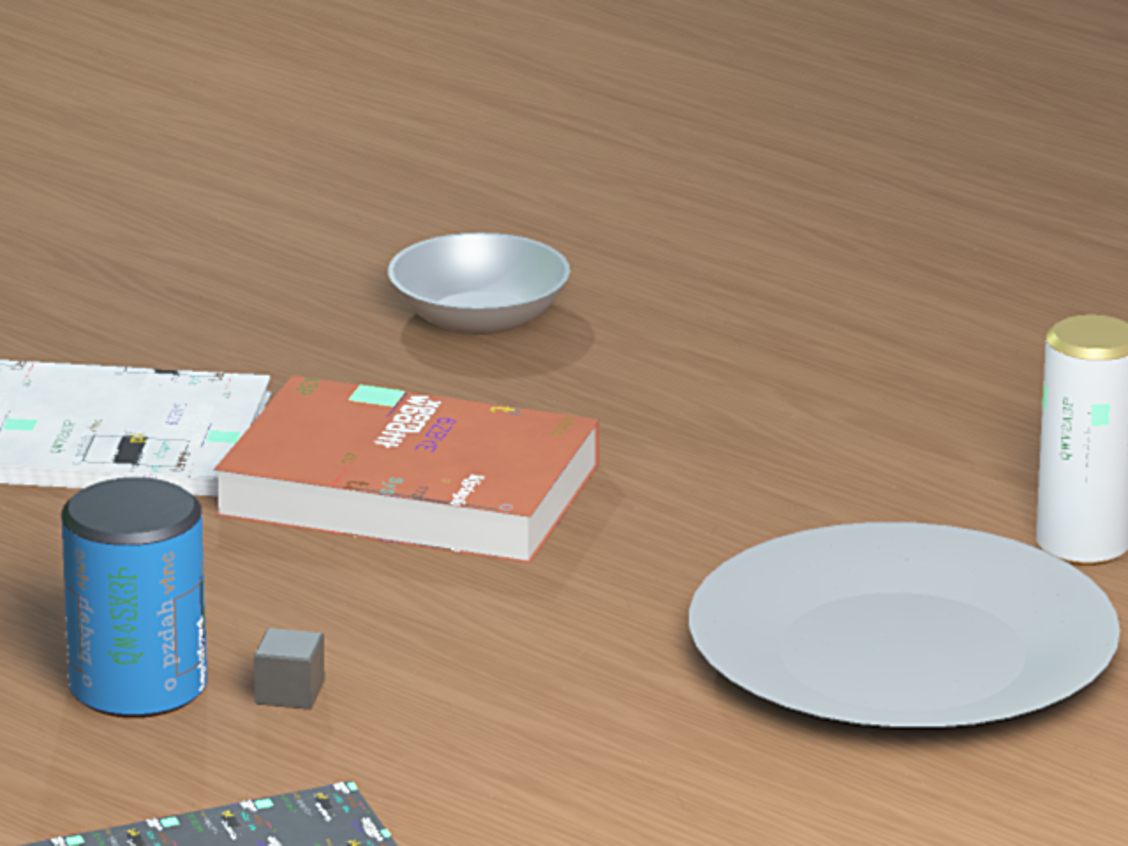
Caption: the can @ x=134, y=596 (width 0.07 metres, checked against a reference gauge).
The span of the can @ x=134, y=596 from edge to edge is 0.07 metres.
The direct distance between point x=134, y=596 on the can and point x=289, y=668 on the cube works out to 0.09 metres.
